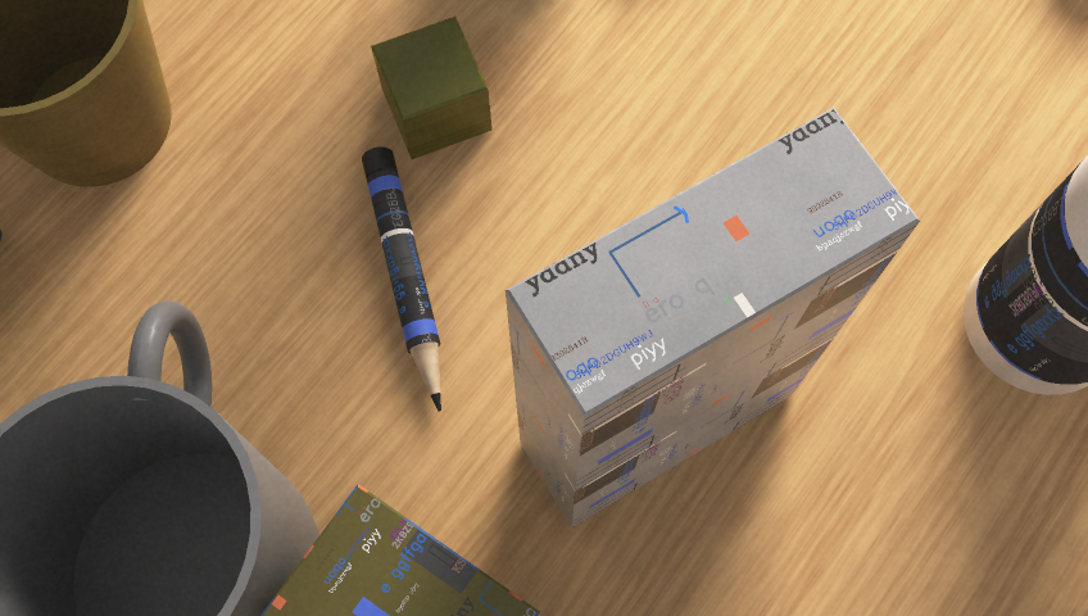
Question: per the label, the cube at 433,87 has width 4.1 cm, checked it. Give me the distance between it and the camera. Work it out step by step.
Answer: Real size = 4.1 cm (from the question)
Edge pixels: (389, 103), (479, 70)
Size in pixels = sqrt((479 - 389)^2 + (103 - 70)^2) = 96 px
Focal length ≈ 1200 px
Distance = focal length * real size / size in pixels = 1200 * 4.1 / 96 = 51.2 cm
